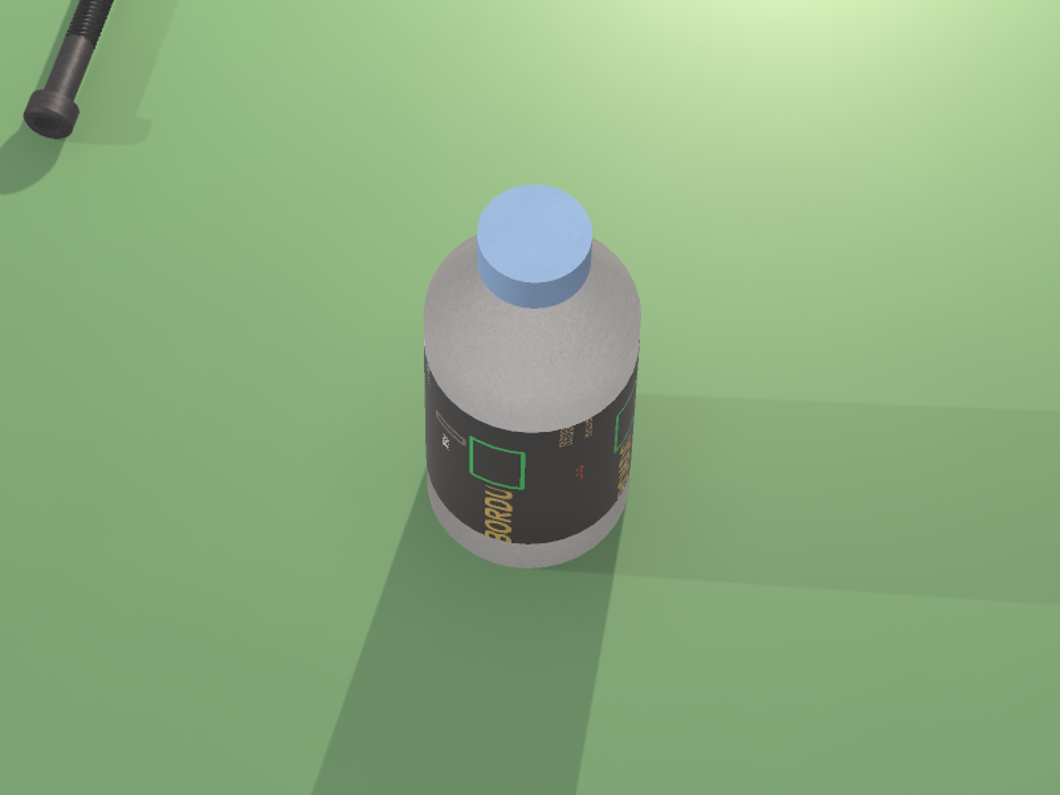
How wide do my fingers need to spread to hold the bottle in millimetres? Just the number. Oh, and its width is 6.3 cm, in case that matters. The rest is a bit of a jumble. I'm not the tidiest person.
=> 63
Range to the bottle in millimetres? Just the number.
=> 1181
